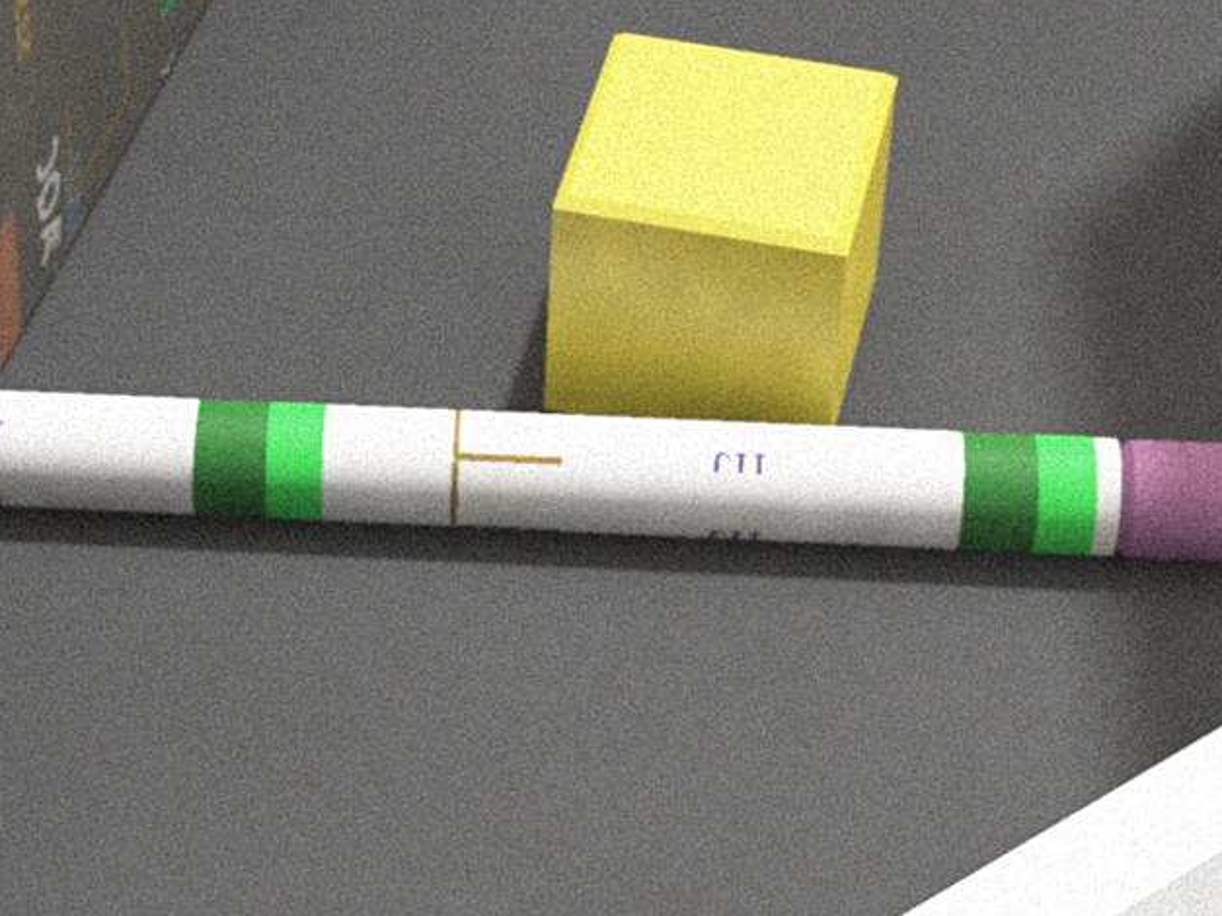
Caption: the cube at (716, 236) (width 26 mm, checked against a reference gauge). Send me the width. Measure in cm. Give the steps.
True size = 2.6 cm, as given
There's nothing to calculate: the width is 2.6 cm.
